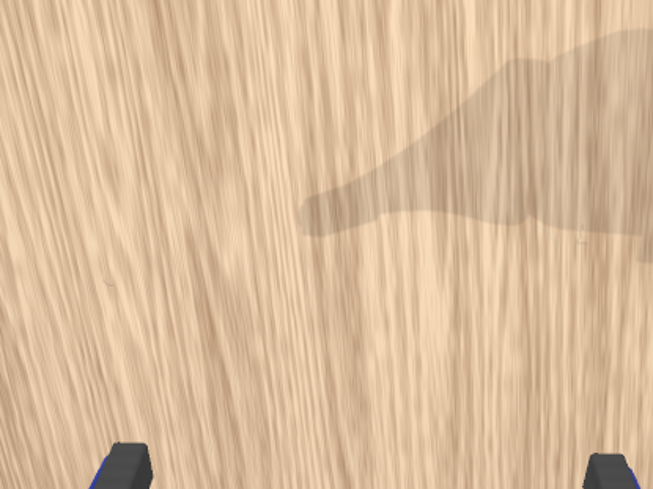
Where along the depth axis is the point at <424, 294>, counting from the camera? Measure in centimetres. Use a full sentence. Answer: Measured from the camera, the point at <424, 294> is 18.6 centimeters away.
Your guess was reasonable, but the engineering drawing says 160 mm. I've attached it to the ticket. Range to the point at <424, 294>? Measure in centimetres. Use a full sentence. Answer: The point at <424, 294> sits 16 centimeters from the camera.
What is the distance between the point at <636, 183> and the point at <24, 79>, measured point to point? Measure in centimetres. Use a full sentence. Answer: The 3D distance between the point at <636, 183> and the point at <24, 79> comes to 13.1 centimeters.
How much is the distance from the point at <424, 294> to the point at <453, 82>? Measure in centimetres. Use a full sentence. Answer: A string stretched from the point at <424, 294> to the point at <453, 82> would measure 4.7 centimeters.
